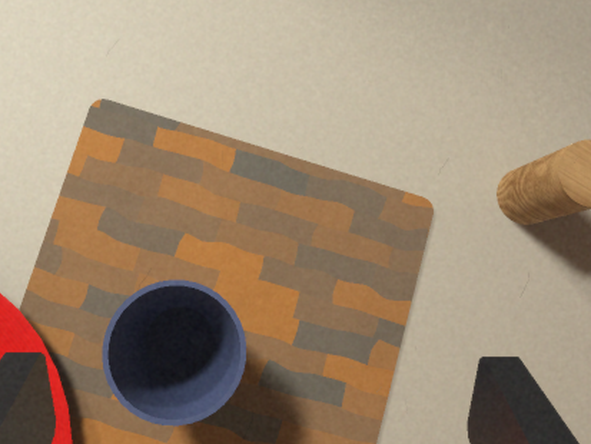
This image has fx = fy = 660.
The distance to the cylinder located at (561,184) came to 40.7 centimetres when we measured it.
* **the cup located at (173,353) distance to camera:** 43.6 centimetres
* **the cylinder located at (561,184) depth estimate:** 40.7 centimetres
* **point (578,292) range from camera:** 49 centimetres
